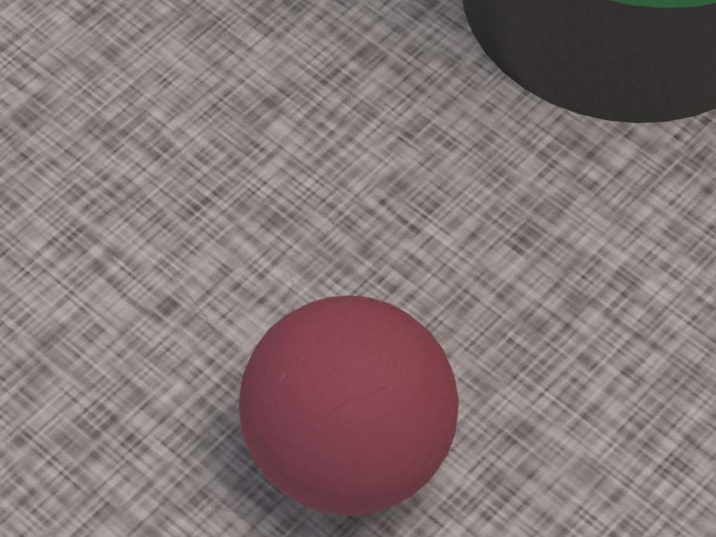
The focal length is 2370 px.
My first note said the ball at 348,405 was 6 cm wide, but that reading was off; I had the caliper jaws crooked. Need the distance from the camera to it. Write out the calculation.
Real span: about 4.2 cm
Edge pixels: (239, 391), (457, 418)
Span in pixels = sqrt((457 - 239)^2 + (418 - 391)^2) = 220 px
Depth = focal length * real span / span in pixels = 2370 * 4.2 / 220 = 45.2 cm
